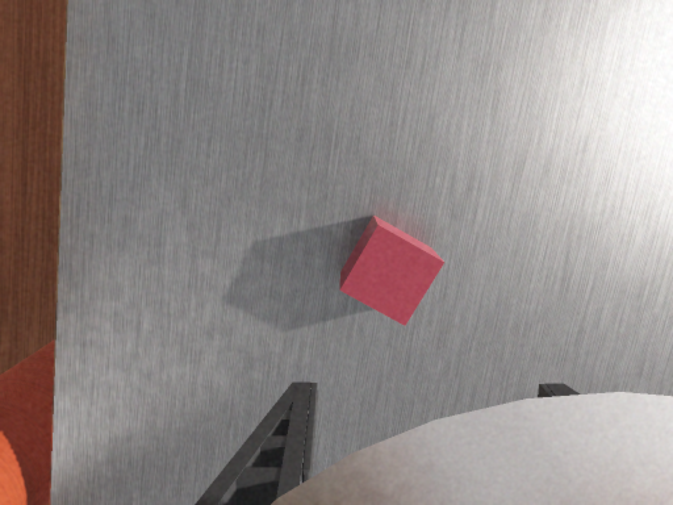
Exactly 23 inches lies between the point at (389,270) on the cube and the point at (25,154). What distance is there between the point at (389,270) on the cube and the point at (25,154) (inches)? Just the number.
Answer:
23
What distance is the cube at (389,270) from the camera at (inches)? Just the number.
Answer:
6.7
